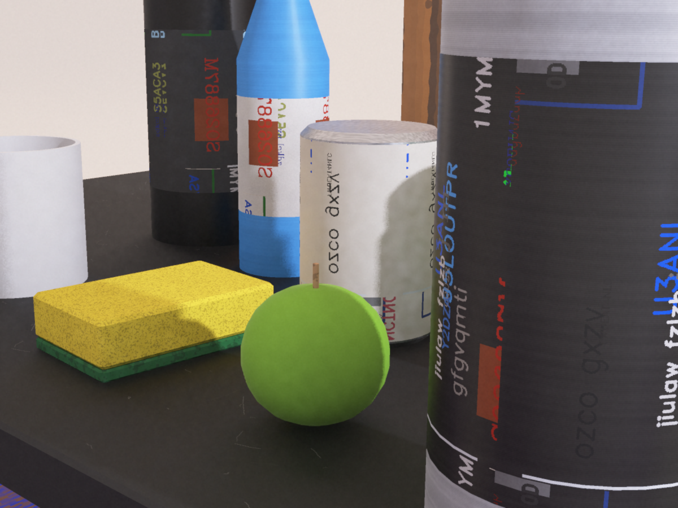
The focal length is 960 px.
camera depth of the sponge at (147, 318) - 45 centimeters
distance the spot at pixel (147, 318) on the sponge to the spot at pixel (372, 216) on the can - 11.8 centimeters
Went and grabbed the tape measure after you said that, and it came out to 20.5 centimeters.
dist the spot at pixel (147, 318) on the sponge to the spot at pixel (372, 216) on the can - 20.5 centimeters
